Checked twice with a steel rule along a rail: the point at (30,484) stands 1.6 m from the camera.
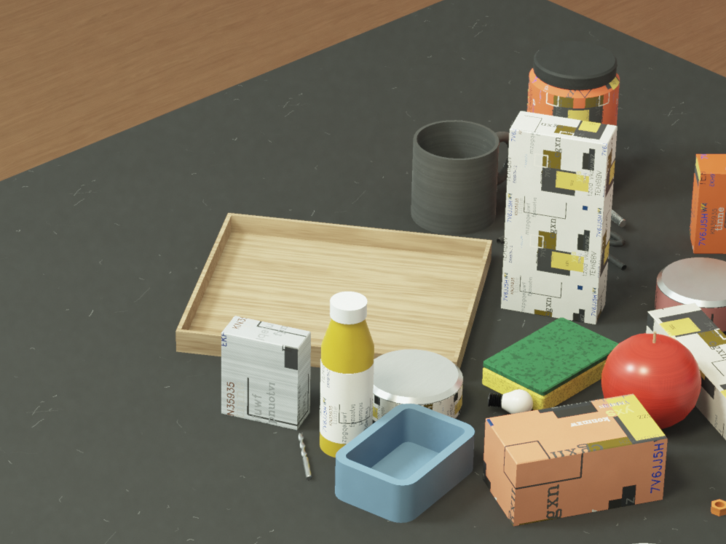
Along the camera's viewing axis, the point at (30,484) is 1.6 m out.
